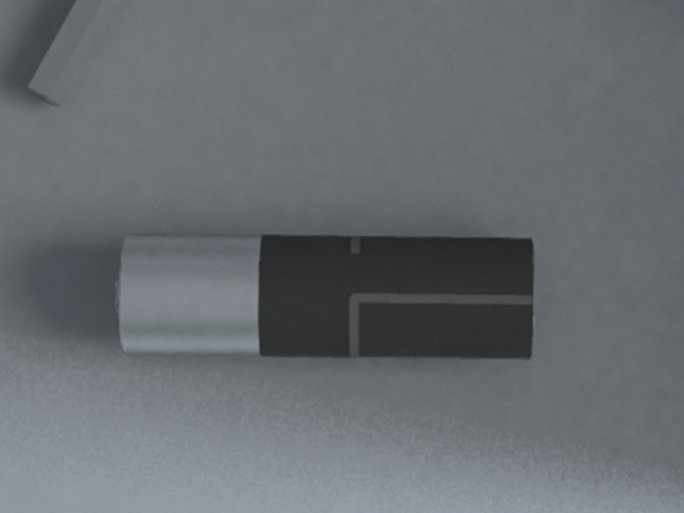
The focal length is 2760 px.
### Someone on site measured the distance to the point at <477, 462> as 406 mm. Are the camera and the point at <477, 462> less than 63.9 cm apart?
yes

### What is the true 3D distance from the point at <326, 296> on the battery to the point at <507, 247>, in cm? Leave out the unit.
2.7

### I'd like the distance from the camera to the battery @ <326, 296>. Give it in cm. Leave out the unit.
39.1

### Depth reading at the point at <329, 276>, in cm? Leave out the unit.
39.2

